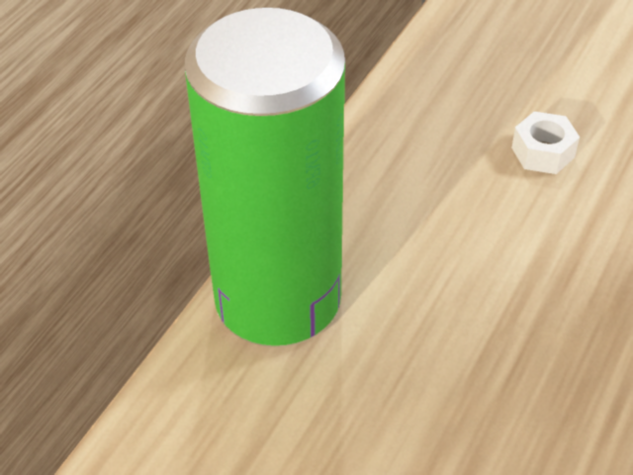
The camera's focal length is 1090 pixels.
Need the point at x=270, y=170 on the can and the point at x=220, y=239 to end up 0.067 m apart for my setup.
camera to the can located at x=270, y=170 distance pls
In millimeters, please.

Around 362 mm.

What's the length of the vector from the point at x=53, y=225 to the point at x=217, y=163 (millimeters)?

Around 419 mm.

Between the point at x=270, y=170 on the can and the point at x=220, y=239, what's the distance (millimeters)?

Around 49 mm.

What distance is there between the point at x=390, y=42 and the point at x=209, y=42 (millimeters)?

Around 914 mm.

